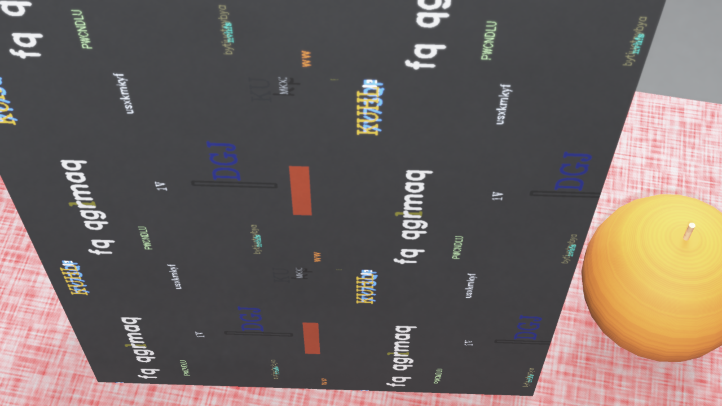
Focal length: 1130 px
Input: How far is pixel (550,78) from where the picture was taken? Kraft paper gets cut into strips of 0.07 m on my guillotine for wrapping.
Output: Approximately 0.317 m
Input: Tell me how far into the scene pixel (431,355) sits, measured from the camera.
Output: Approximately 0.473 m
